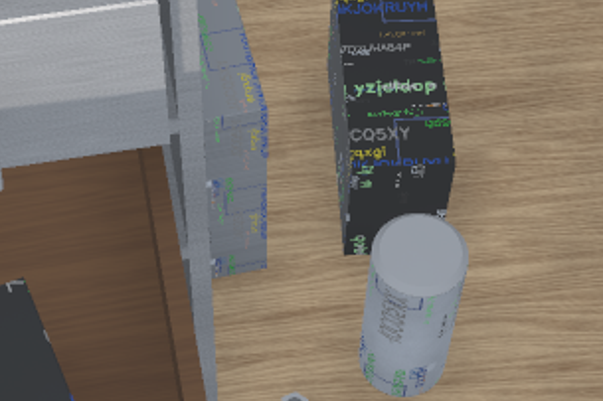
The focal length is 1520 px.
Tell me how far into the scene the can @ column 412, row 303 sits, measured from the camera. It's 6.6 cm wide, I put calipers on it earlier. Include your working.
Physical size = 6.6 cm, as given
Edges: (367, 299), (455, 310)
Apparent size = √((455 − 367)² + (310 − 299)²) = 89 px
Depth = focal length × physical size ÷ apparent size = 1520 × 6.6 ÷ 89 = 112.7 cm
